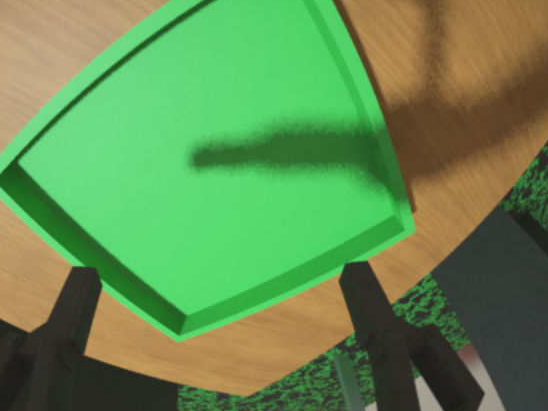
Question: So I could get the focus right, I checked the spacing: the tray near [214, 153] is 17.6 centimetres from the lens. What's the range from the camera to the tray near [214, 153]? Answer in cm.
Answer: 17.6

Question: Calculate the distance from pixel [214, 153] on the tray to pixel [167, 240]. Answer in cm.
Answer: 7.3

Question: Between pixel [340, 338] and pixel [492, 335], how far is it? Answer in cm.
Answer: 149.9

